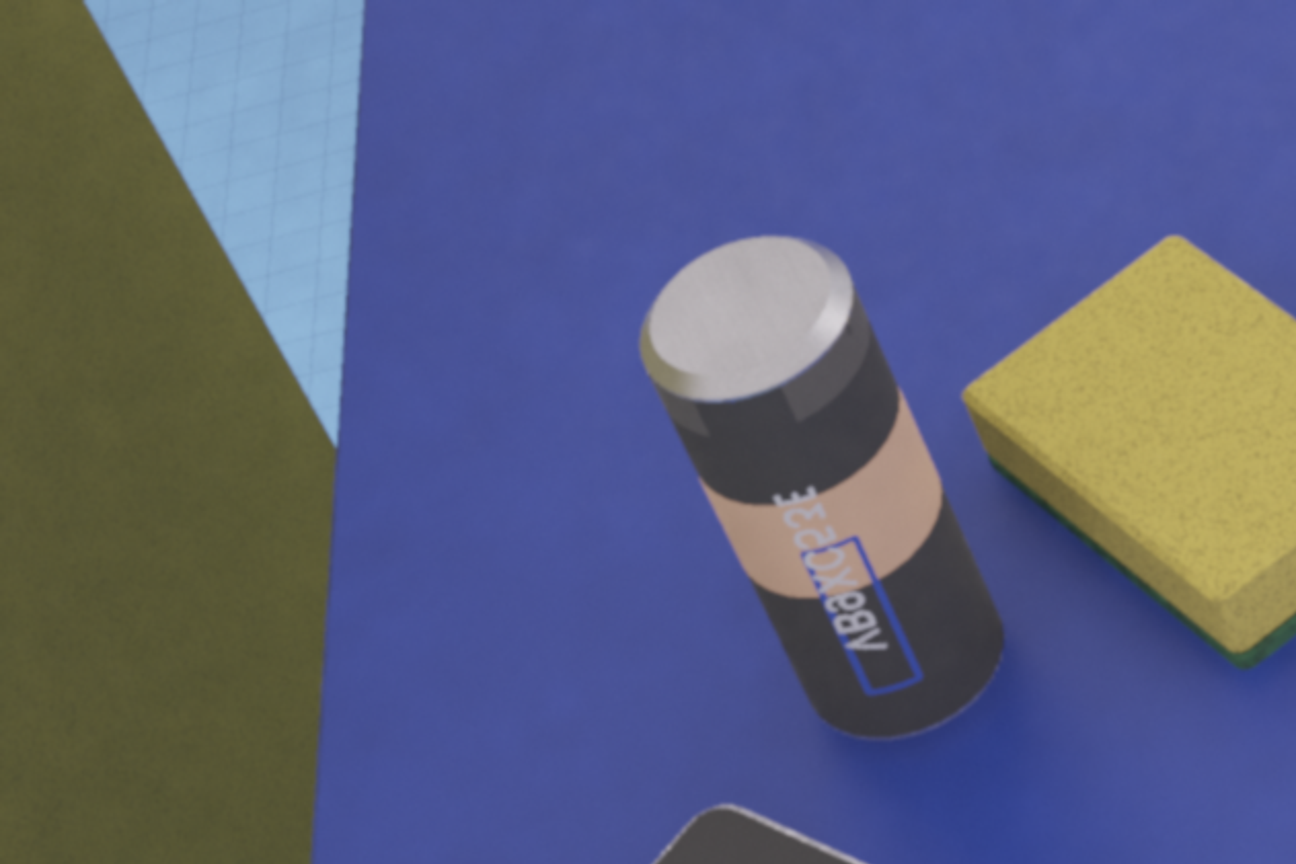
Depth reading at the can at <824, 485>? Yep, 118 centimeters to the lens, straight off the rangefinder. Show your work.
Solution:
Distance from the camera = 118.0 cm (from the question)
Answer: 118.0 cm
